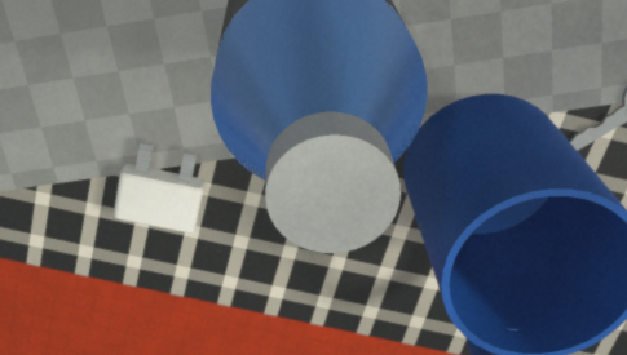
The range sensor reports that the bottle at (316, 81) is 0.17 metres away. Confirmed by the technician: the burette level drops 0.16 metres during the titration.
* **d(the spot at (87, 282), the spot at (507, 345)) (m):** 1.08
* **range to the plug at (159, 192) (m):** 0.34
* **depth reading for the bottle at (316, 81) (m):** 0.17
